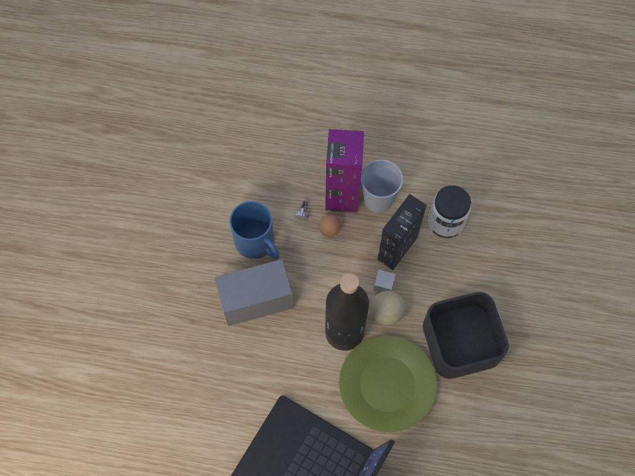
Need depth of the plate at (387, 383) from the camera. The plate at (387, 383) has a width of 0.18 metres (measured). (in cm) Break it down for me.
Actual size: about 18.0 cm (given)
Opposite edges: (339, 384), (436, 384)
Size in the image = 436 - 339 = 97 px
Focal length: about 910 px
Distance from the camera = focal length * actual size / size in the image = 910 * 18.0 / 97 = 168.9 cm
